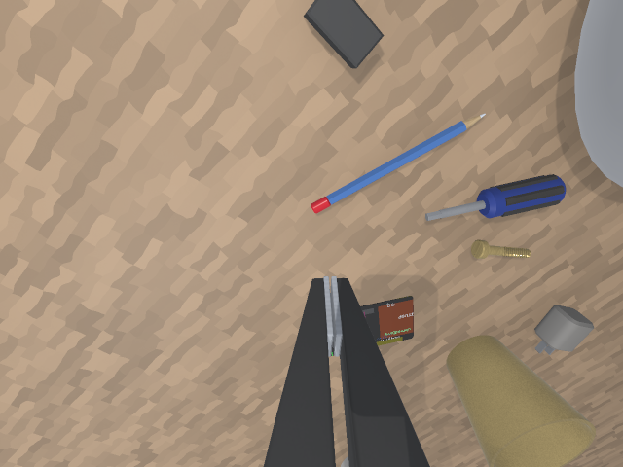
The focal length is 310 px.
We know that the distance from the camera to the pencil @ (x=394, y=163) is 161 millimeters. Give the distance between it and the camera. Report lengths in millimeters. 161 millimeters
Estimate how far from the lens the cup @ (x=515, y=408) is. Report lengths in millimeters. 187 millimeters
